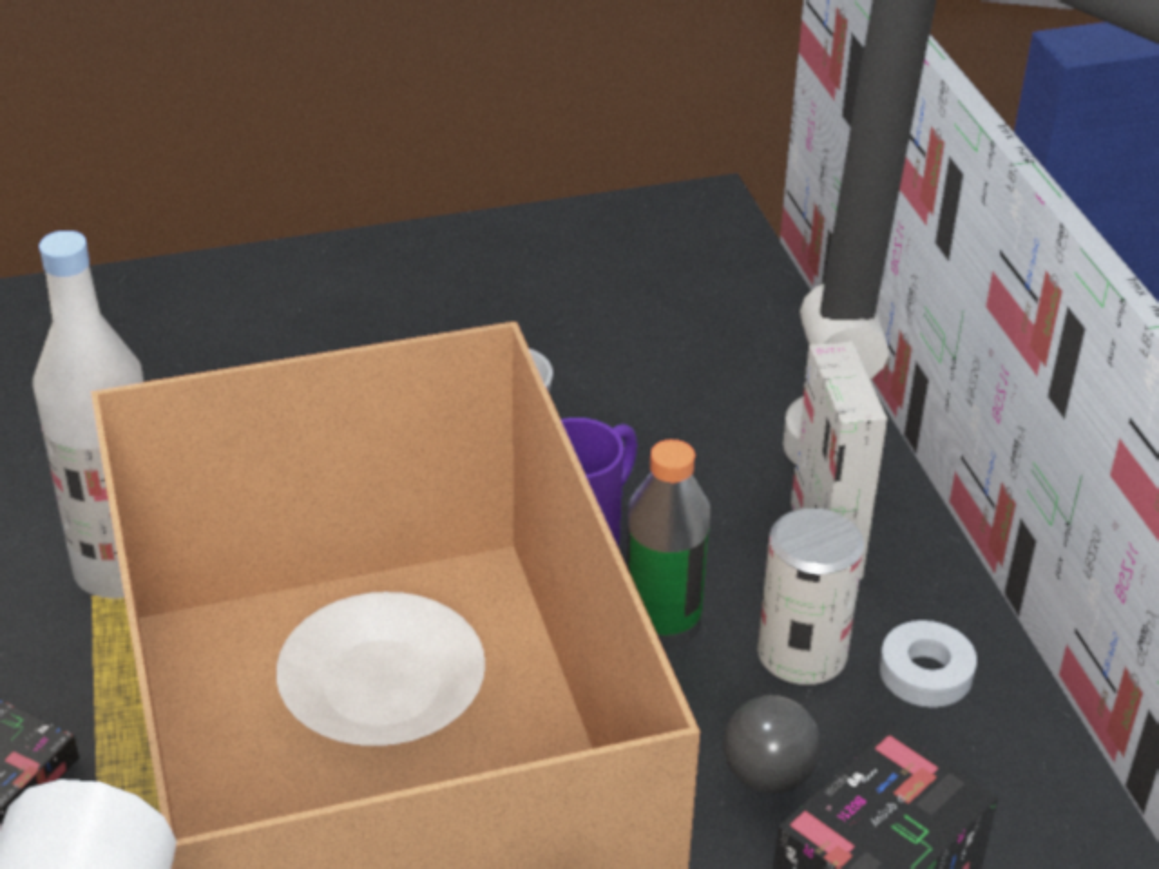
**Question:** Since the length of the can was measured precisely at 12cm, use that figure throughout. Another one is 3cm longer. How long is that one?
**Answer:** 15cm

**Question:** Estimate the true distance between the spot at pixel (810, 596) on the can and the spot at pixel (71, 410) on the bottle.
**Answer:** 48cm

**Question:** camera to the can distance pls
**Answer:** 124cm

